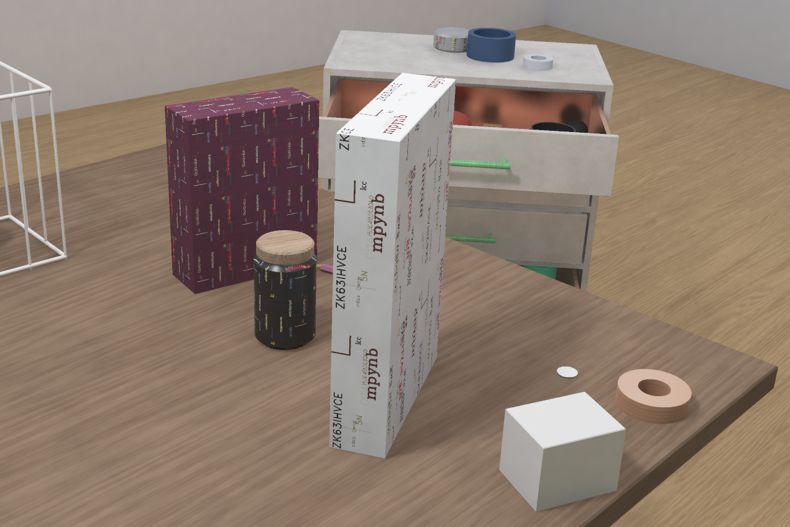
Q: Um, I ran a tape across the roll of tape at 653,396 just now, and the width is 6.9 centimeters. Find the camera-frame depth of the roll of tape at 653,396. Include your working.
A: Real size = 6.9 cm (your figure)
Edges: (617, 390), (689, 402)
Apparent size = sqrt((689 - 617)**2 + (402 - 390)**2) = 73 px
Focal length ~ 1100 px
Distance from the camera = focal length * real size / apparent size = 1100 * 6.9 / 73 = 104.0 cm
